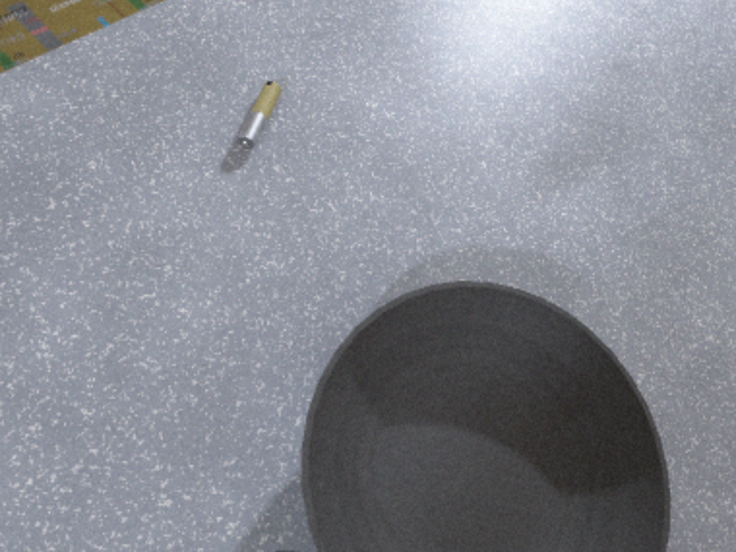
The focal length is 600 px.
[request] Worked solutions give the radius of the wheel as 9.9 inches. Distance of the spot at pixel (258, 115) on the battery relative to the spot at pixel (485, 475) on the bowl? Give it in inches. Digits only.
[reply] 8.9
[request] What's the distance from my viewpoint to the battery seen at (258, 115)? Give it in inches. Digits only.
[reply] 13.3
